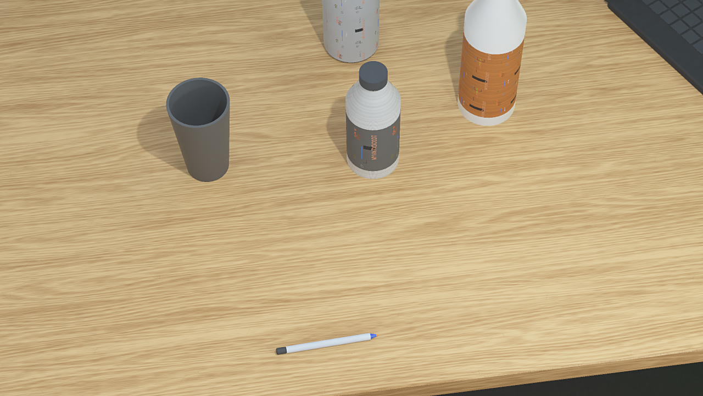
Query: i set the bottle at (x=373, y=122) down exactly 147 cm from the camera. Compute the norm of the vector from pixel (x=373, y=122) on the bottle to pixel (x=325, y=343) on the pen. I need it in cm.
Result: Straight-line distance, pixel (x=373, y=122) on the bottle to pixel (x=325, y=343) on the pen: 24 cm.
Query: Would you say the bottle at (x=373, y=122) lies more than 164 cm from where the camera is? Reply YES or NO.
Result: NO
